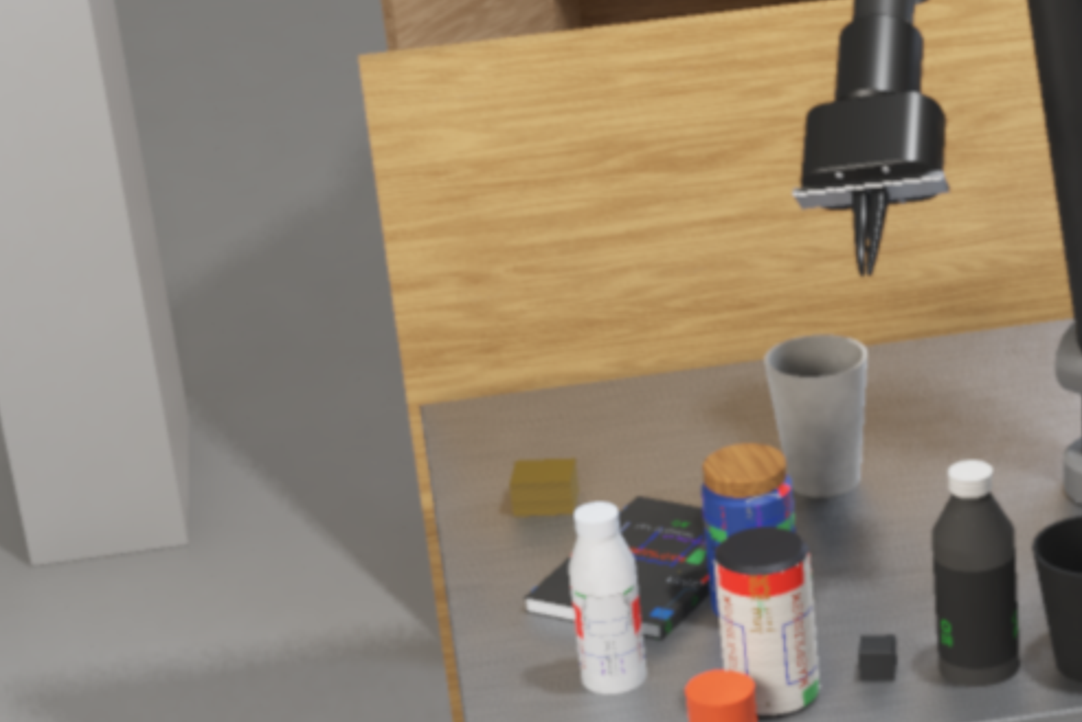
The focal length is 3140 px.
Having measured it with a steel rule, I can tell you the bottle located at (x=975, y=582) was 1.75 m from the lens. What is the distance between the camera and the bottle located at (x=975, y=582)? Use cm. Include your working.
Depth: about 175.0 cm (as stated)
Answer: 175.0 cm
